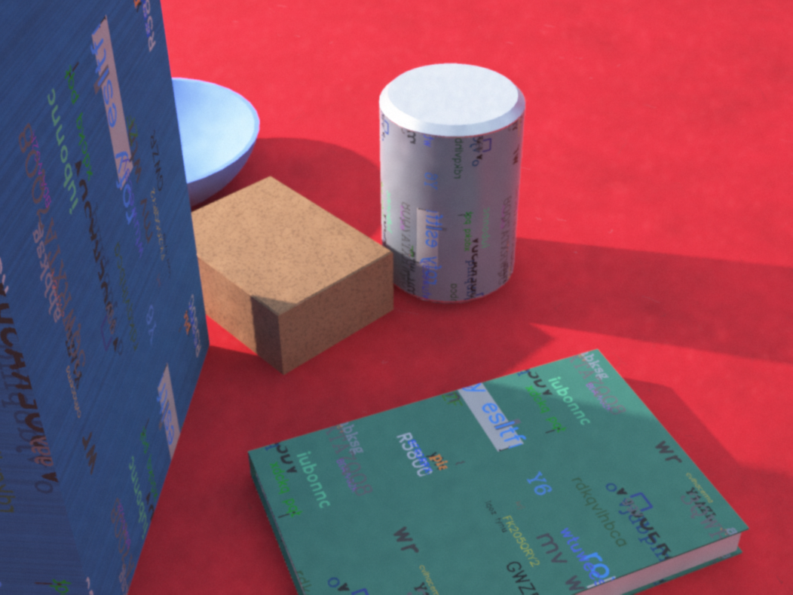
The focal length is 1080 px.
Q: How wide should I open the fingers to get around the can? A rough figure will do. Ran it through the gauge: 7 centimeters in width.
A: That's given as 7 centimeters.
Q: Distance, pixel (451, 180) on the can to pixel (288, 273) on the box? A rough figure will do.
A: I get 9 centimeters.
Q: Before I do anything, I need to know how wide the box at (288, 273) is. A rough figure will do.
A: 11 centimeters
